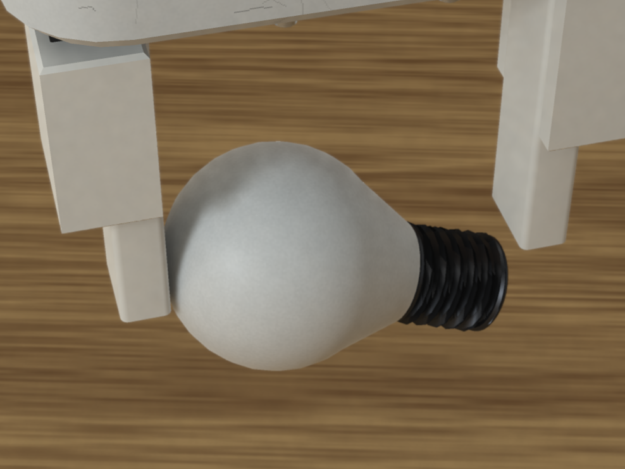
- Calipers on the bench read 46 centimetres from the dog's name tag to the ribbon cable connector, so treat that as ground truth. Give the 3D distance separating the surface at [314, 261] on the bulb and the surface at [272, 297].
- approx. 1.2 centimetres
